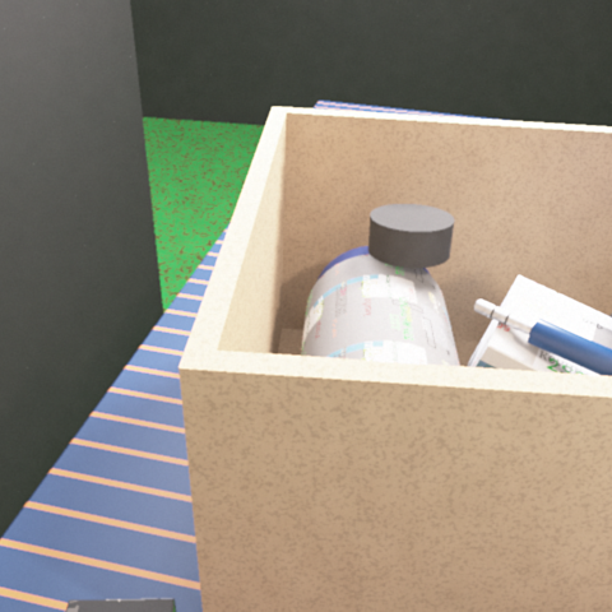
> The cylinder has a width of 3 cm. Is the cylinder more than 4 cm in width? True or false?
false
